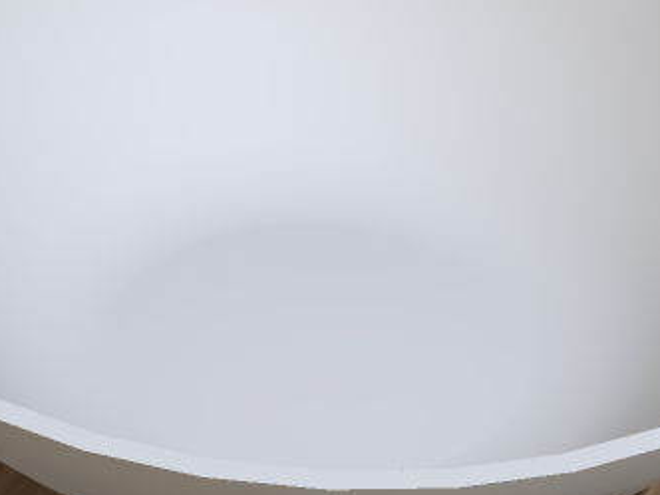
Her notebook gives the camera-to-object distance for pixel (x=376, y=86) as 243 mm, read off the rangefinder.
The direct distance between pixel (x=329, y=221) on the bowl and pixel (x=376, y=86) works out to 21 mm.
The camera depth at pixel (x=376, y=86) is 243 mm.
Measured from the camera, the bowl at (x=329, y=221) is 233 mm away.
